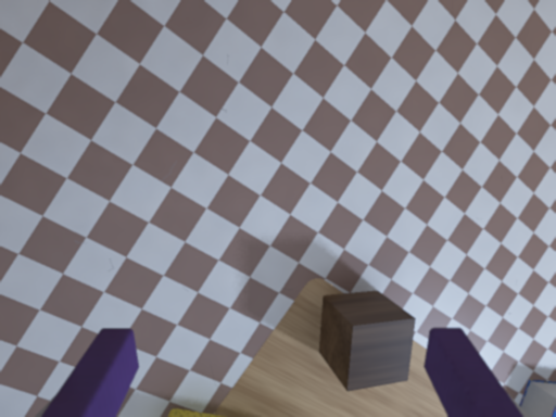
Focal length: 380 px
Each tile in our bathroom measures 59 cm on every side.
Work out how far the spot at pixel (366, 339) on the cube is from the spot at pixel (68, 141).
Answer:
20.3 cm
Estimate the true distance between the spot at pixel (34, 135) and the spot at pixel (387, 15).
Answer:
21.7 cm
